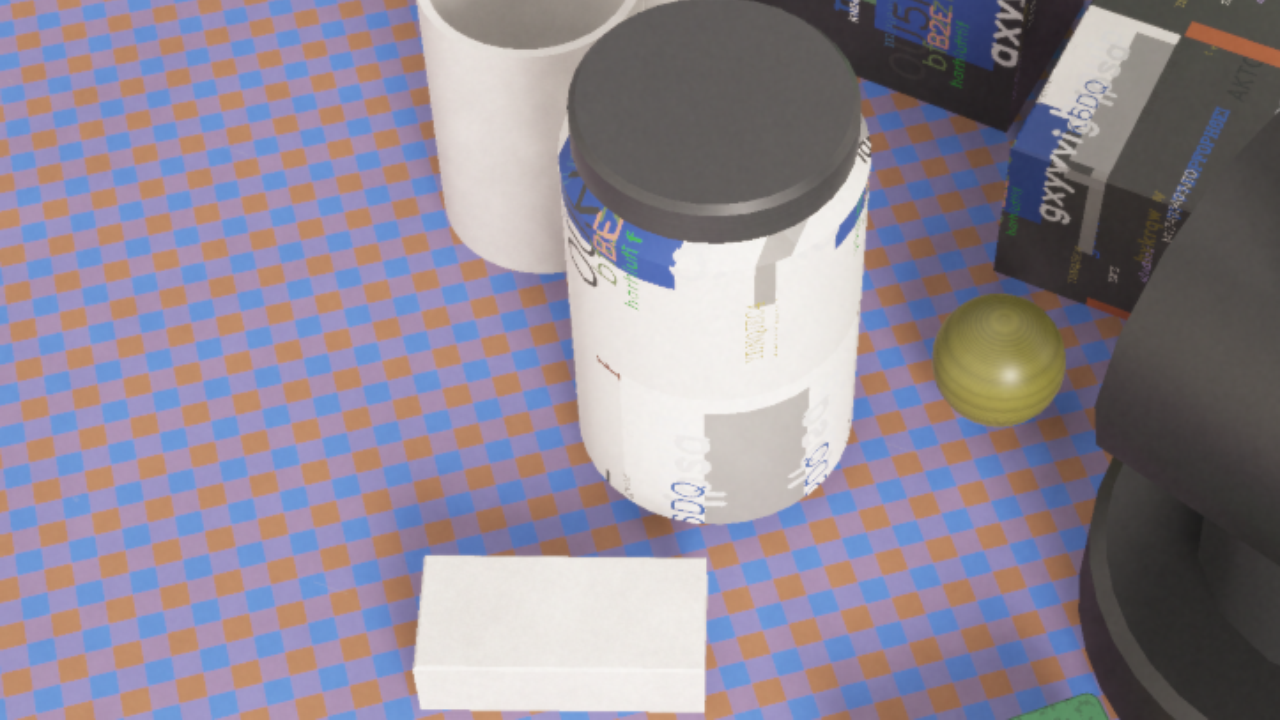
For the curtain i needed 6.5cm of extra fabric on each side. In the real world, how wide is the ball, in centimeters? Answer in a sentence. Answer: The width across the ball works out to 3.8cm.
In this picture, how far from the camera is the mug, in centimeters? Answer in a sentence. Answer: The z-distance from the camera to the mug is 71.3cm.
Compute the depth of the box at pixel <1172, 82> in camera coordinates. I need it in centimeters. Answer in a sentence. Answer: The depth of the box at pixel <1172, 82> is 74.9cm.
